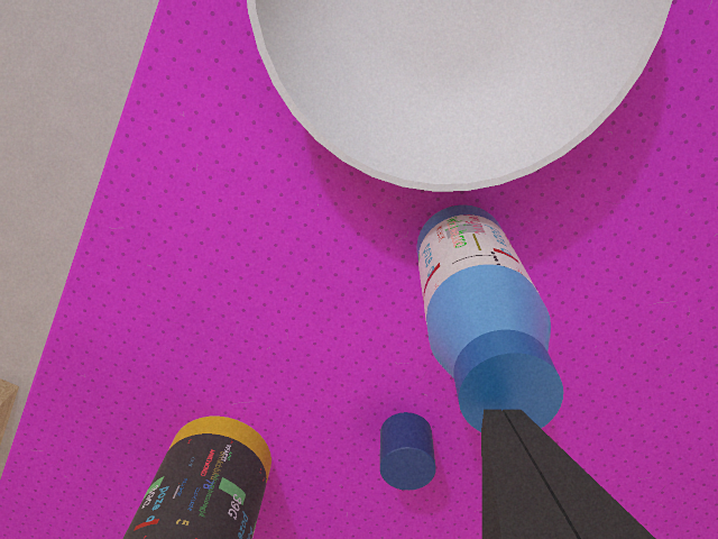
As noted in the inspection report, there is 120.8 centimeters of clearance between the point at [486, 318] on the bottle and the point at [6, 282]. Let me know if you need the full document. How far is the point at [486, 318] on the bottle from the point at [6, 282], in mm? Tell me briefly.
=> Using the given value, 1208 mm.
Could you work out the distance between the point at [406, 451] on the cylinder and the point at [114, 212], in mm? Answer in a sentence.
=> It comes to 162 mm.
